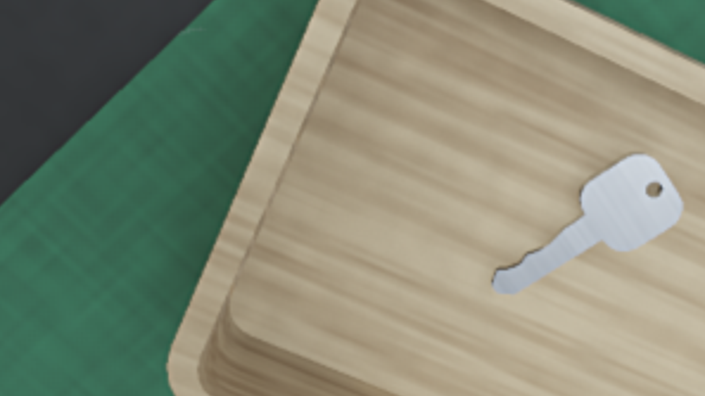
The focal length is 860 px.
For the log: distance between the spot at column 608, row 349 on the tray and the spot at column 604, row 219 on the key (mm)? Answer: 35 millimeters
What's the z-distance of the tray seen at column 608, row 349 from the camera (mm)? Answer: 203 millimeters
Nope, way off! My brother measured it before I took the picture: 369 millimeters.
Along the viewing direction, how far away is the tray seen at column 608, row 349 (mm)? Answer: 369 millimeters
